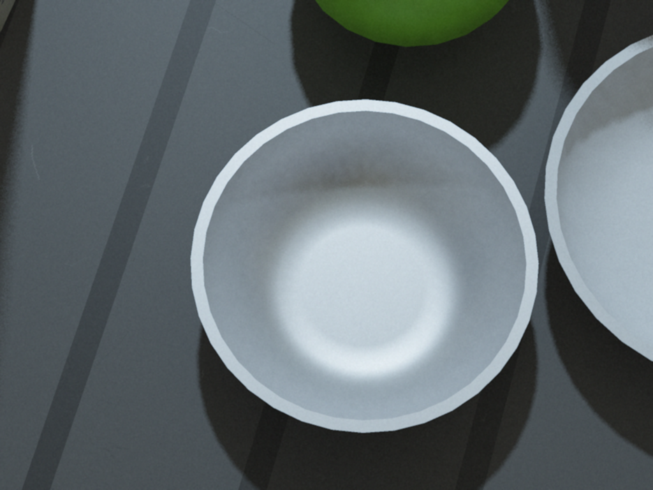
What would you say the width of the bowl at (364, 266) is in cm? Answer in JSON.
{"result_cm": 8.7}
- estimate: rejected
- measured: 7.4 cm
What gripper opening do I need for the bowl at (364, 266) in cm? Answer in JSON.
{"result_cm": 7.4}
